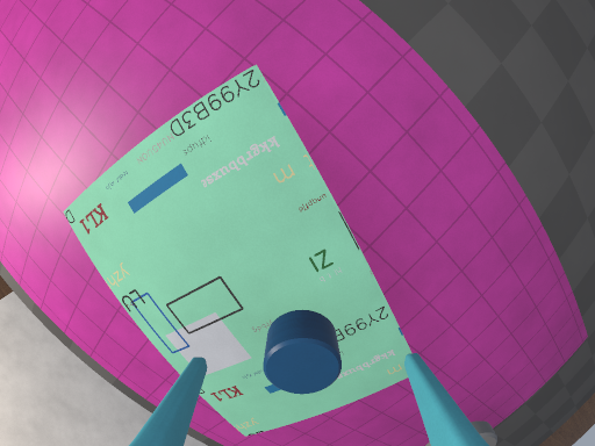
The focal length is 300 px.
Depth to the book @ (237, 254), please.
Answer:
14cm
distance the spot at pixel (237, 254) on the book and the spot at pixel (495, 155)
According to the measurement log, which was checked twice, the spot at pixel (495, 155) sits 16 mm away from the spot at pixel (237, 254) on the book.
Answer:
I think there's been a mix-up: it looks like 16cm, not 16 mm.
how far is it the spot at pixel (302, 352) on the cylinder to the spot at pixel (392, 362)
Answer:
7cm
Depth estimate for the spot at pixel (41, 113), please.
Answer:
14cm
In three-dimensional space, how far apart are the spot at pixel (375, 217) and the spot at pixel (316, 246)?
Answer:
5cm
